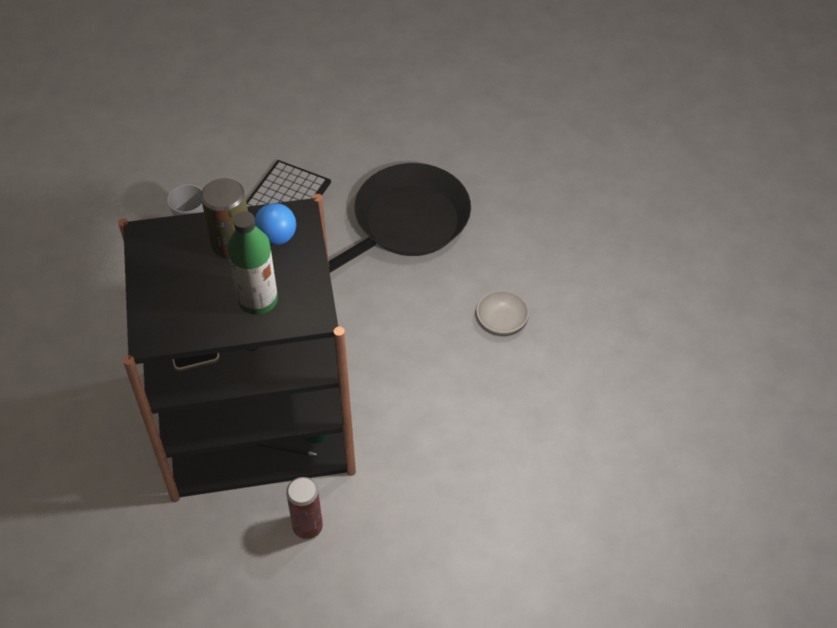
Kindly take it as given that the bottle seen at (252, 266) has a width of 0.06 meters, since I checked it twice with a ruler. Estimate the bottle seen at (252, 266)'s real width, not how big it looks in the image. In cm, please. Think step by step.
Real size ~ 6.0 cm, as given
There's nothing to calculate: the width is 6.0 cm.
